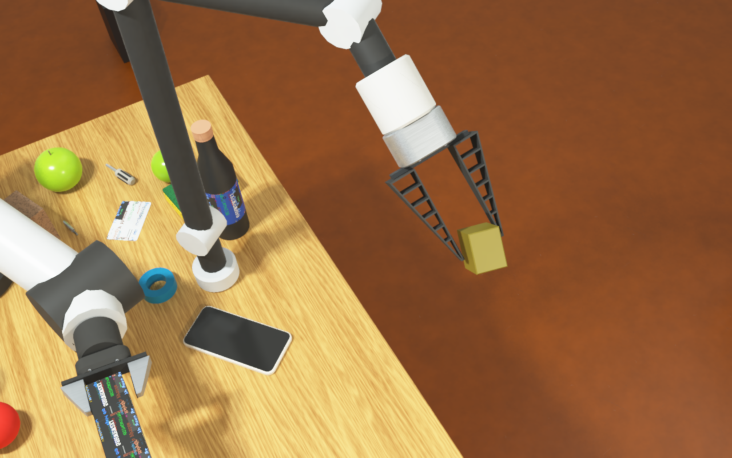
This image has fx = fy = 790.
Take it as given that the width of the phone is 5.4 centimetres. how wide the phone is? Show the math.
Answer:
True span = 5.4 cm (given)
So the width is 5.4 cm.
